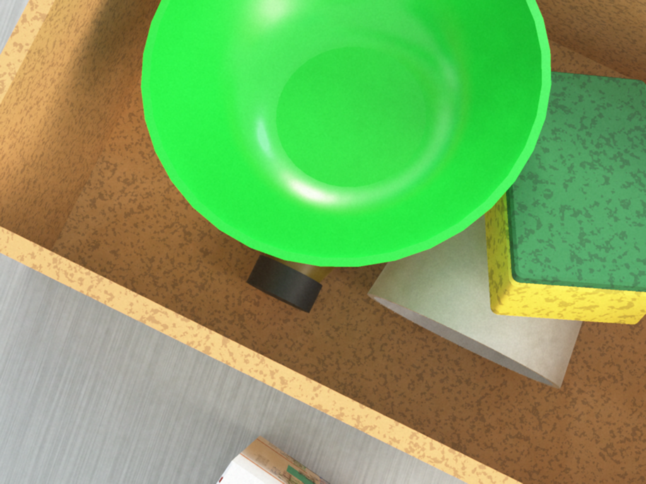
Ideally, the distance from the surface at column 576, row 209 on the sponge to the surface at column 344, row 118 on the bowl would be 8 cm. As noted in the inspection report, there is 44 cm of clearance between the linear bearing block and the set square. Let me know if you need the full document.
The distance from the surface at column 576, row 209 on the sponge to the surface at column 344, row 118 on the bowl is 9 cm.
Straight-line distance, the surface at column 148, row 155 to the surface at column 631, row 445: 25 cm.
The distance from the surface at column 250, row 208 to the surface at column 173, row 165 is 4 cm.
